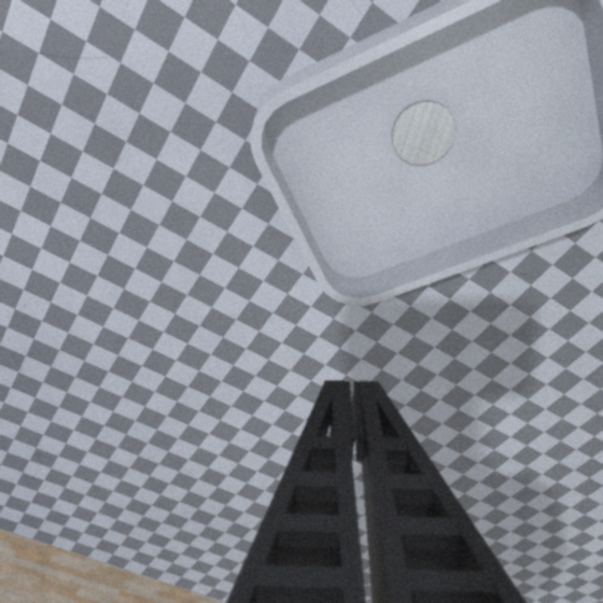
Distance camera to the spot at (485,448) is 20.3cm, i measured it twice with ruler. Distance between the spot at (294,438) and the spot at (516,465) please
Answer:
8.6cm.
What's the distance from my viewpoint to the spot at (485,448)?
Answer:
20.3cm.
